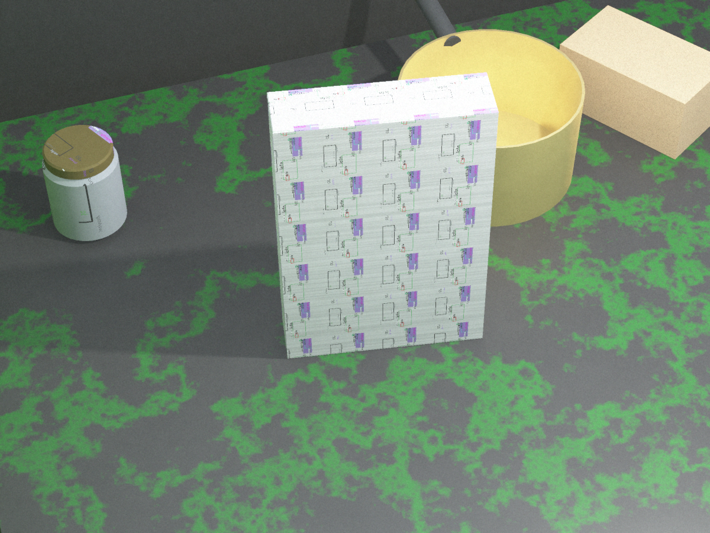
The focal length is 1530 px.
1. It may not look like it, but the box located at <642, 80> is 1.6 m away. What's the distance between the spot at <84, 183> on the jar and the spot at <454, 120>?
0.4 m
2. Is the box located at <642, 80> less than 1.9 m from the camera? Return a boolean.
true
